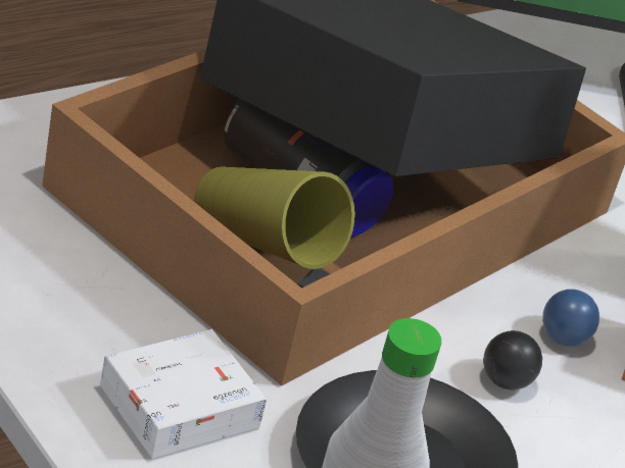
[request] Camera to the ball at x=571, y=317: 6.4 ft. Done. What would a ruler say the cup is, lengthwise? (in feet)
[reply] 0.5
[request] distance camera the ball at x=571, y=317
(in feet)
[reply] 6.4
